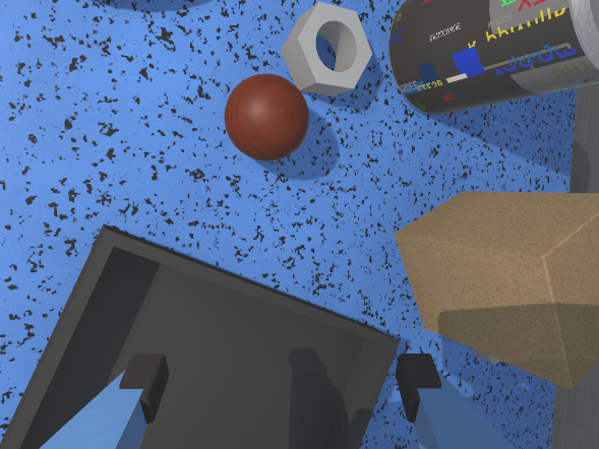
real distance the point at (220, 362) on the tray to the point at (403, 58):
195 millimetres
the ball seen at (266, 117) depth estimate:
175 millimetres
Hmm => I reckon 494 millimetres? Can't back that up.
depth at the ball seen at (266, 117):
175 millimetres
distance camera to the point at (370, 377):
237 millimetres
